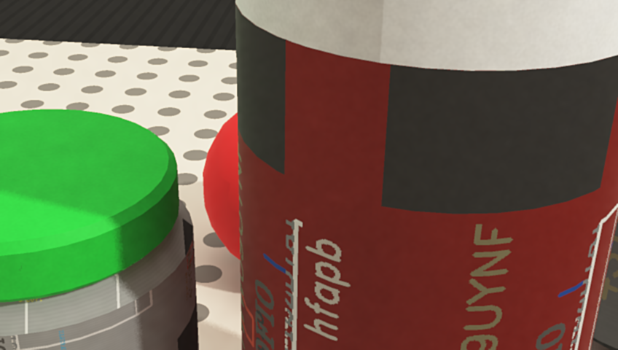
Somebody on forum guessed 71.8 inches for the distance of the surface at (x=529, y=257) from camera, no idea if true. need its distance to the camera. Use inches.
6.7
